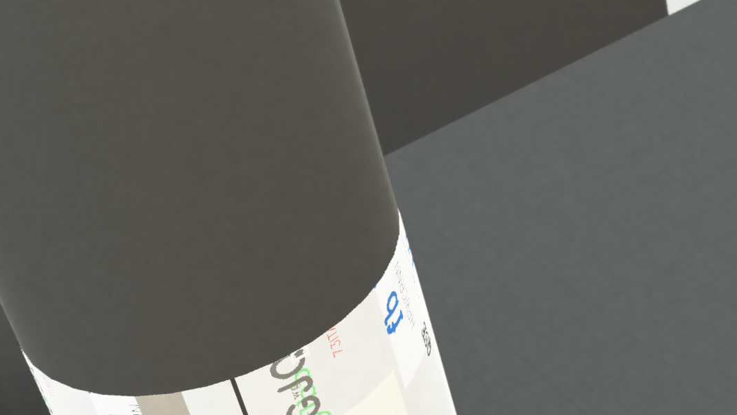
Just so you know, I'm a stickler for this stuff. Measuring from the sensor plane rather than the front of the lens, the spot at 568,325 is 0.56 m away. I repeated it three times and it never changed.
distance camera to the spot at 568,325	0.56 m
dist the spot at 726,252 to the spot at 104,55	0.343 m
